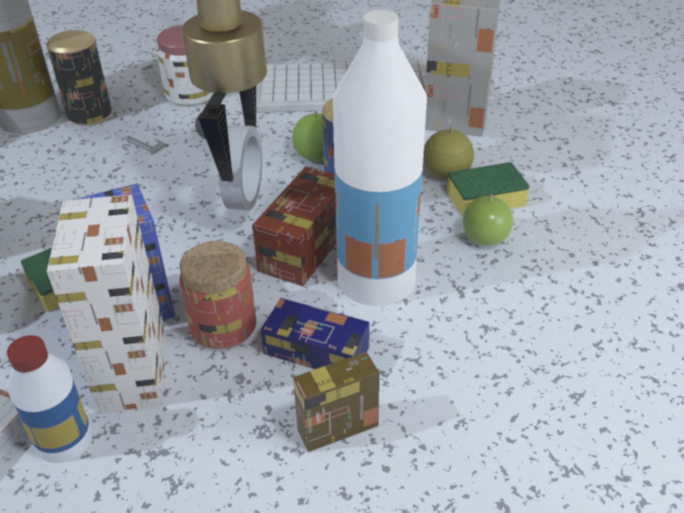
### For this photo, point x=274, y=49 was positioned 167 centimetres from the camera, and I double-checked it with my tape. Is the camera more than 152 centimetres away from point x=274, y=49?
yep

